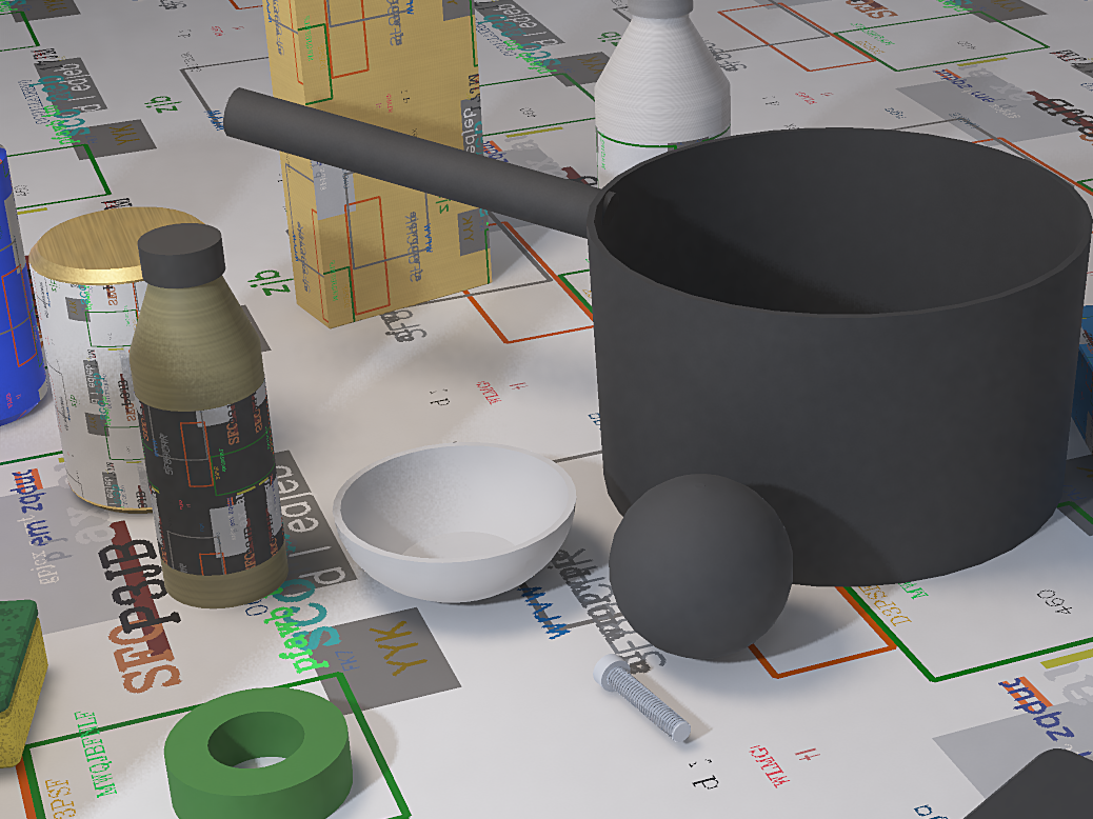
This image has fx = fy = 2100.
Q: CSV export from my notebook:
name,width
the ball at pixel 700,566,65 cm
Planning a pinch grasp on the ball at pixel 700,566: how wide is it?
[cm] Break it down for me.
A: 65 cm can't be right, so I'll go by the picture.
Distance ≈ 74.6 cm
Opposite edges: (609, 566), (792, 566)
Apparent span = 792 − 609 = 183 px
Real span = distance × apparent span ÷ focal length = 74.6 × 183 ÷ 2100 = 6.5 cm
